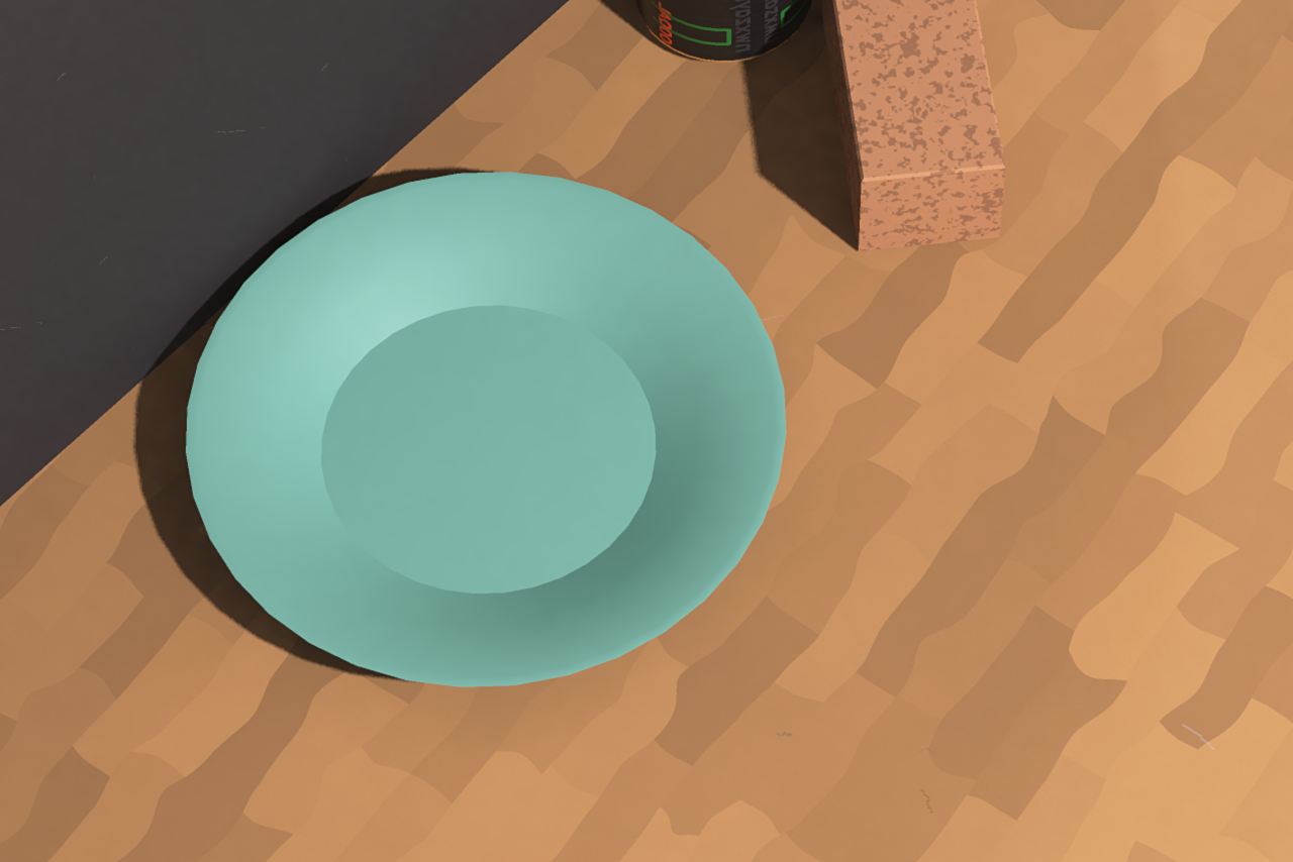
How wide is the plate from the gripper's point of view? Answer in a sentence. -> I'd put it at 17 centimeters.
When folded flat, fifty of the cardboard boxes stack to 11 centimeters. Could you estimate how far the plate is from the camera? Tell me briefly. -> Roughly 121 centimeters from the viewpoint.
